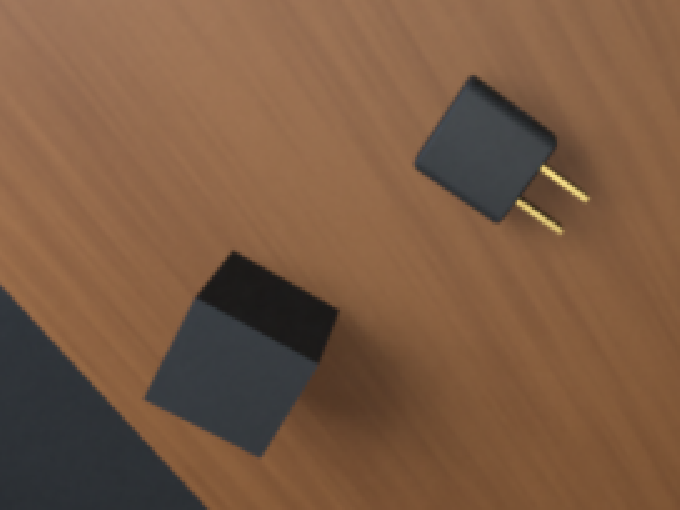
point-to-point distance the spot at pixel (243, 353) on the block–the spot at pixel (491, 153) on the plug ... 96 millimeters
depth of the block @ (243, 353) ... 258 millimeters
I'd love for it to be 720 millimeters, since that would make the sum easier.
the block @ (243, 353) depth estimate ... 258 millimeters
